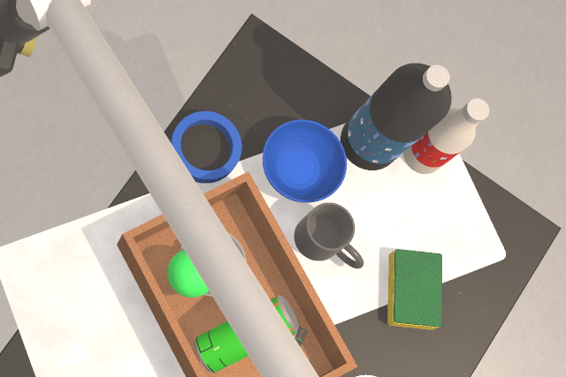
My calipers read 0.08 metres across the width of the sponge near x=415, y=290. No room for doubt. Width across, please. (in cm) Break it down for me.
Physical span ≈ 8.0 cm, as given
No estimate is needed, so the answer is 8.0 cm.
